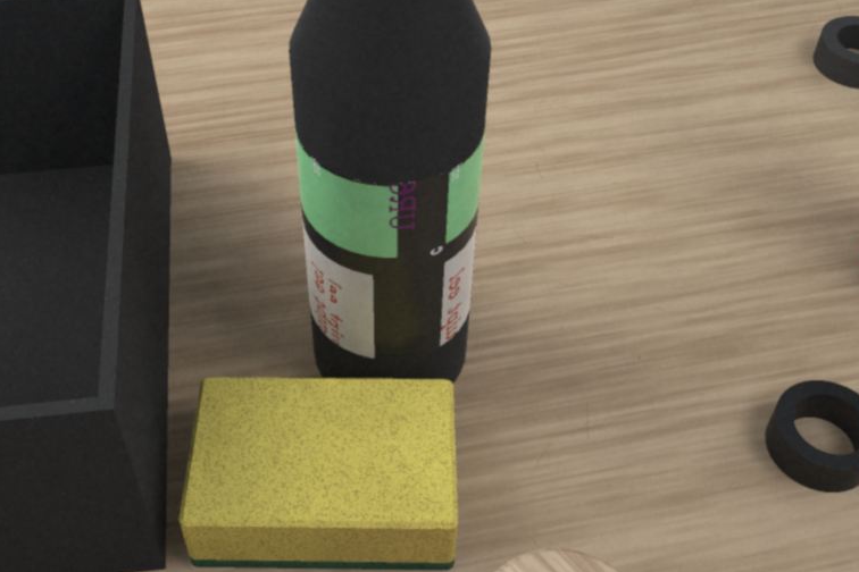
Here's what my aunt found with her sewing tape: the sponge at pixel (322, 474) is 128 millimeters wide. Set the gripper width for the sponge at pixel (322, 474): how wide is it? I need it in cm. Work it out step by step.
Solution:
Real size = 12.8 cm (as stated)
There's nothing to calculate: the width is 12.8 cm.
